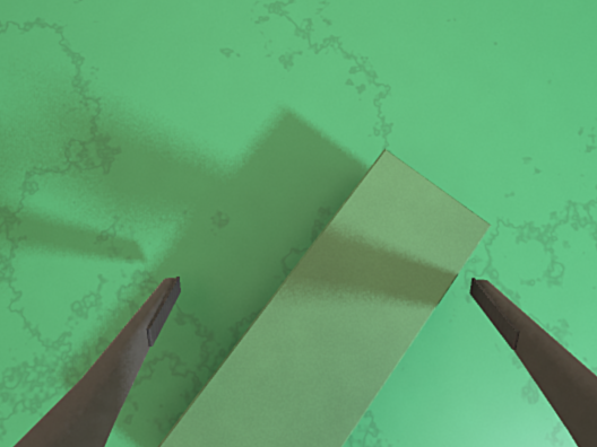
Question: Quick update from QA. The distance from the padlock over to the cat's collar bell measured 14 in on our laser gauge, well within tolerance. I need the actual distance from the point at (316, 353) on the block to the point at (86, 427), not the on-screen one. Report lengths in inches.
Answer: 2.9 in.

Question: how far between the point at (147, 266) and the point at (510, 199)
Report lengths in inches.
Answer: 6.2 in.

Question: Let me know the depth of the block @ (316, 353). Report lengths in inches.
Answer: 5.6 in.

